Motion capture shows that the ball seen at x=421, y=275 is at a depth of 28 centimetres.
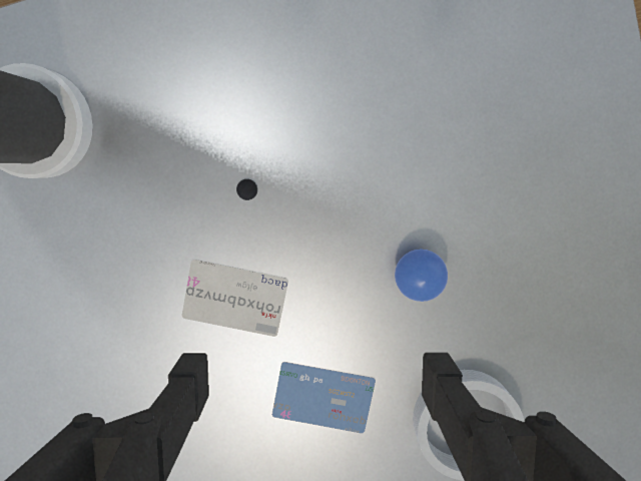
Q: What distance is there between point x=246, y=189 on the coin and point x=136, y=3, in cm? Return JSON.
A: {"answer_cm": 12.7}
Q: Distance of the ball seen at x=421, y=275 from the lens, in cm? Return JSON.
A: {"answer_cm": 28}
